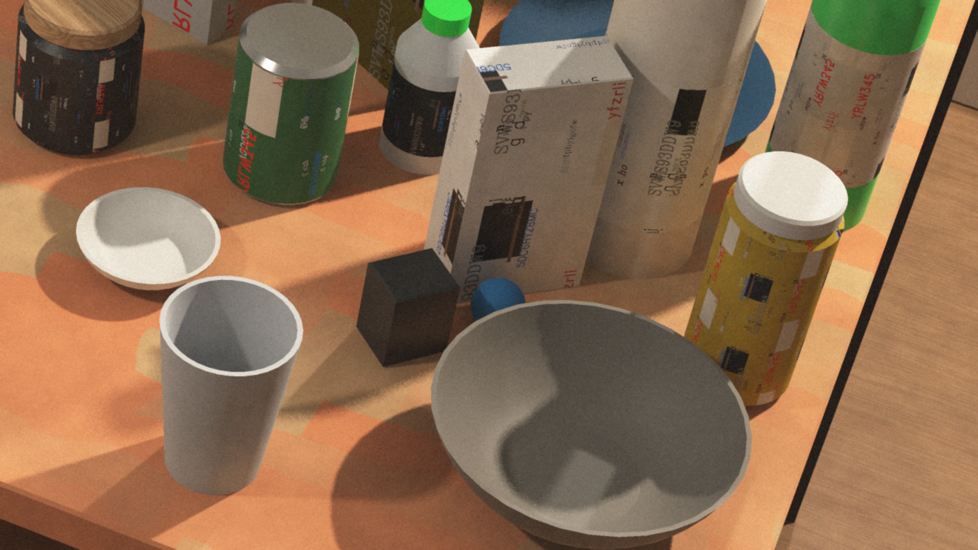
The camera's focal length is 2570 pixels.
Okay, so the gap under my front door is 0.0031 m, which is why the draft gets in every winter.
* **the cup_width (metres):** 0.07
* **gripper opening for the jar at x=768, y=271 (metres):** 0.07
